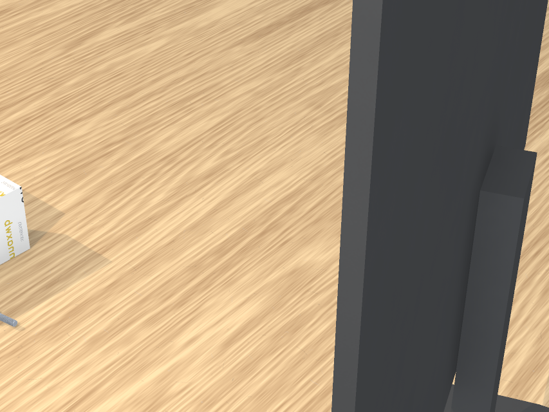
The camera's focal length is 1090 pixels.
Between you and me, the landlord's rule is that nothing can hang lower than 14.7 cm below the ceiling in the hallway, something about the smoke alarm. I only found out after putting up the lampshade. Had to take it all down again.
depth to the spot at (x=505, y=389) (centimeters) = 89.3
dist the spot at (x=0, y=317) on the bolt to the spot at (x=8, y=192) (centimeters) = 12
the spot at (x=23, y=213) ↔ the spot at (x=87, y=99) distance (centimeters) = 31.6
